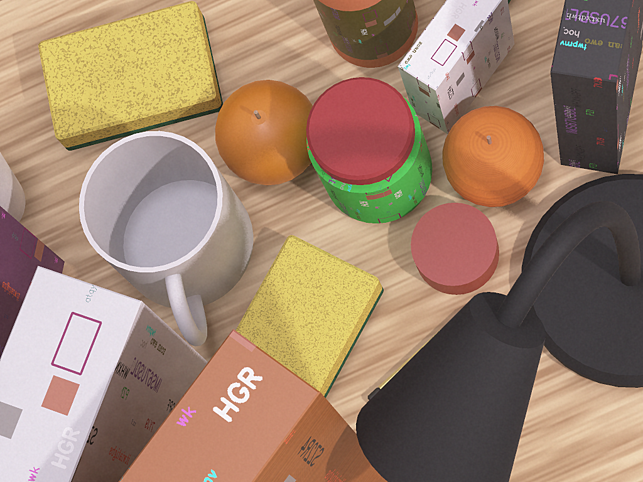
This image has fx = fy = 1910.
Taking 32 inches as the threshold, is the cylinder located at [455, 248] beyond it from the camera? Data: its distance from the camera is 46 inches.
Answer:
yes
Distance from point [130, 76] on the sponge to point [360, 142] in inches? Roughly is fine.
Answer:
7
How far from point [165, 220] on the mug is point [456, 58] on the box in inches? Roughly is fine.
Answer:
9
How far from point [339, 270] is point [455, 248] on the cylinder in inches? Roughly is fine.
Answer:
3
